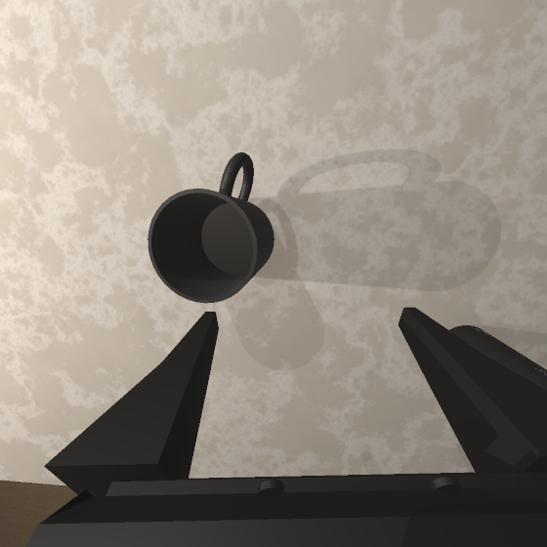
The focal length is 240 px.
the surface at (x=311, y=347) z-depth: 29.2 cm
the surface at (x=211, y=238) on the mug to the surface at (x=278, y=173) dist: 10.3 cm
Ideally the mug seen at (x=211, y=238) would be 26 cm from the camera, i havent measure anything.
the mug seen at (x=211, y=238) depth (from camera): 27.5 cm
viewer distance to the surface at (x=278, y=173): 25.5 cm
